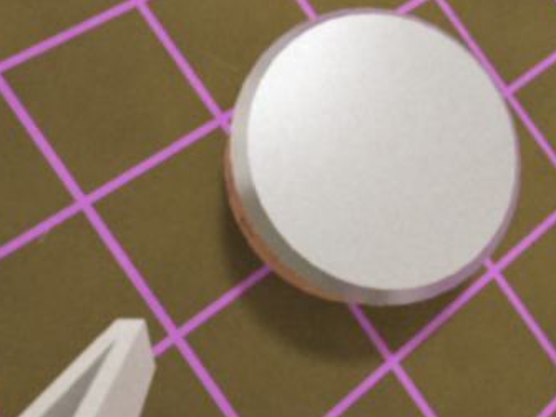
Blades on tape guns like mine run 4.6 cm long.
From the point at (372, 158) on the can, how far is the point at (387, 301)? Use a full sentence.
As the crow flies, the point at (372, 158) on the can to the point at (387, 301) is 3.8 cm.
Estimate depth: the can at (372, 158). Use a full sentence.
Relative to the camera, the can at (372, 158) sits at a depth of 15.2 cm.
